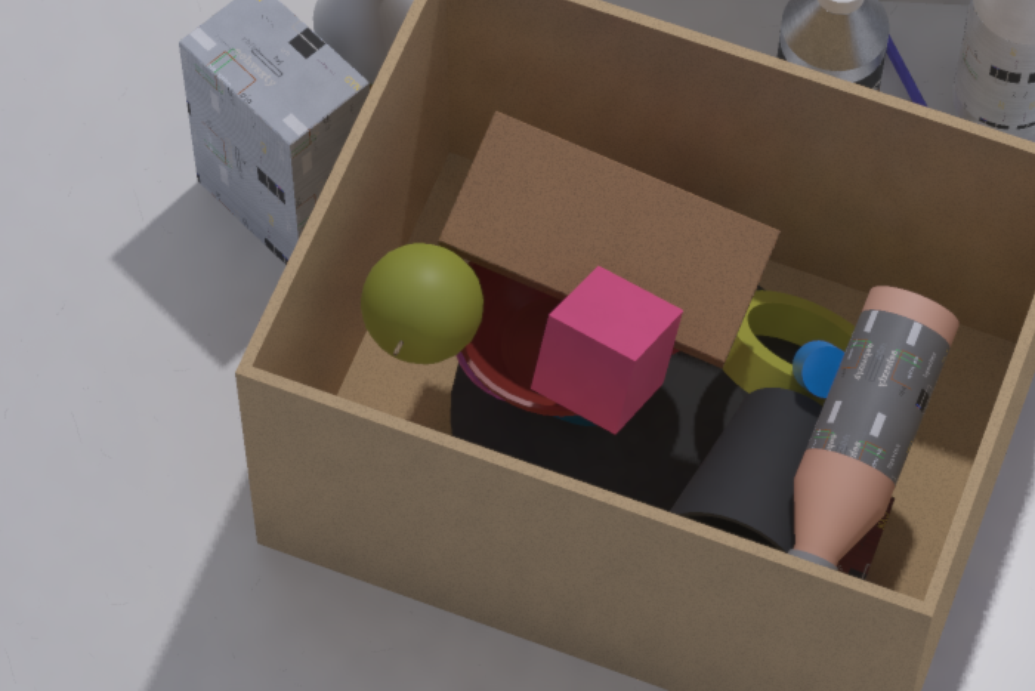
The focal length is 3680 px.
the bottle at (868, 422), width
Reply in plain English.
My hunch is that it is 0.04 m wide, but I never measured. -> Close to 0.05 m.
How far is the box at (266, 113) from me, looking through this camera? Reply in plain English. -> Looks like 2.16 m.
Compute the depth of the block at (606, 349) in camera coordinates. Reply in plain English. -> The block at (606, 349) sits about 2.02 m away.
